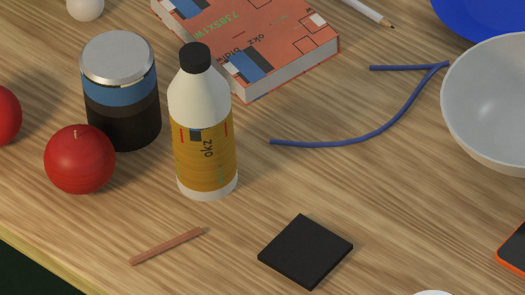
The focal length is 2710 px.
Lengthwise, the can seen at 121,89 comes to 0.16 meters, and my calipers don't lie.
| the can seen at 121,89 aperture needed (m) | 0.09 |
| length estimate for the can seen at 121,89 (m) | 0.16 |
